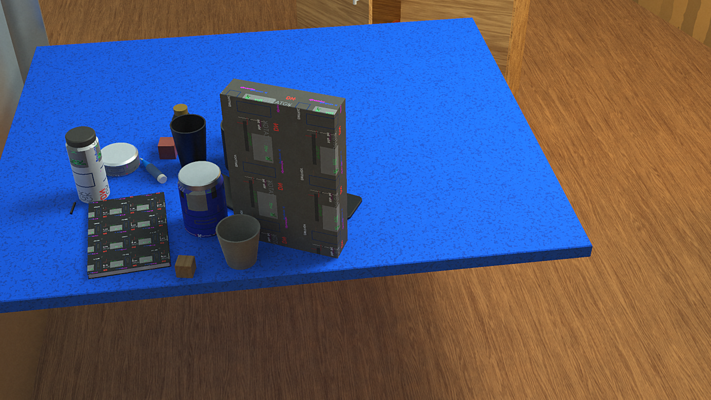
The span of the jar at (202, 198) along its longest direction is 0.14 meters.
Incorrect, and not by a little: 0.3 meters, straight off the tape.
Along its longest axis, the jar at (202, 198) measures 0.3 meters.
